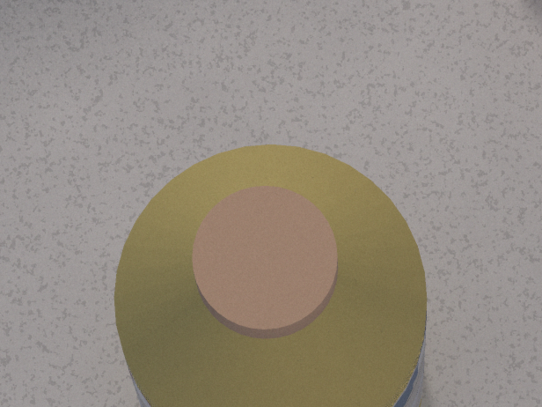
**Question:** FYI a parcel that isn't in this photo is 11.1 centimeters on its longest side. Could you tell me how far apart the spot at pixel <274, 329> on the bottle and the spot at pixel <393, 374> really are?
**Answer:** 5.4 centimeters.

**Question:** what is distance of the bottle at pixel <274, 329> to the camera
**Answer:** 109.2 centimeters.

